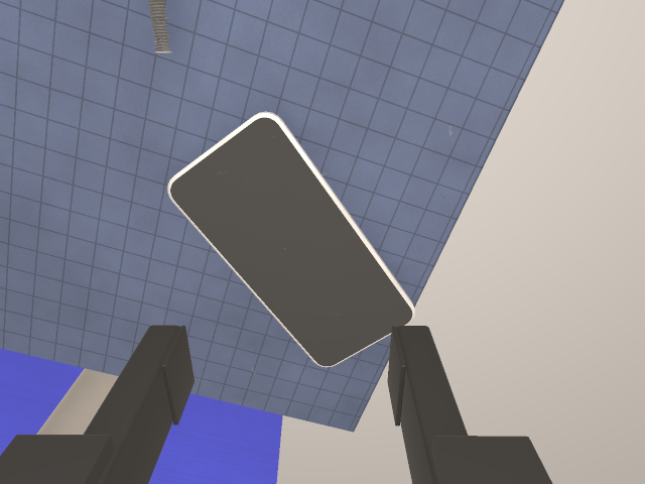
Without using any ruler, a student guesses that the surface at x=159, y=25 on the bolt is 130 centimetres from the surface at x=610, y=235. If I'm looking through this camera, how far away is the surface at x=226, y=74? 21.5 centimetres
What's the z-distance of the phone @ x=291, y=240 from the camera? 24.2 centimetres
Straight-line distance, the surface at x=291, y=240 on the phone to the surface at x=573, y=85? 117.2 centimetres
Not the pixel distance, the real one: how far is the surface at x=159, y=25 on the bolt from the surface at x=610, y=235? 143.8 centimetres
